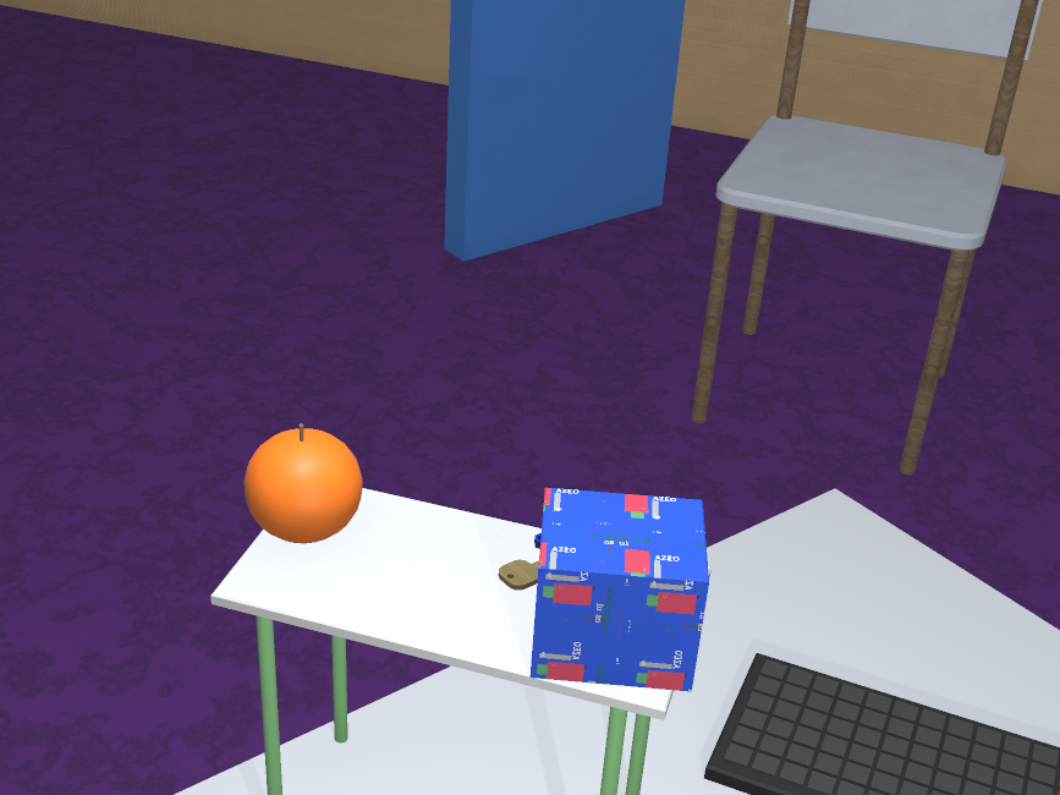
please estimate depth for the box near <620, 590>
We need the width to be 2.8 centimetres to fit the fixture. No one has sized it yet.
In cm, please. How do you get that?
Real size: about 8.3 cm
Edges: (537, 582), (706, 596)
Size in pixels = sqrt((706 - 537)^2 + (596 - 582)^2) = 170 px
Focal length: about 1400 px
Depth = focal length * real size / size in pixels = 1400 * 8.3 / 170 = 68.4 cm
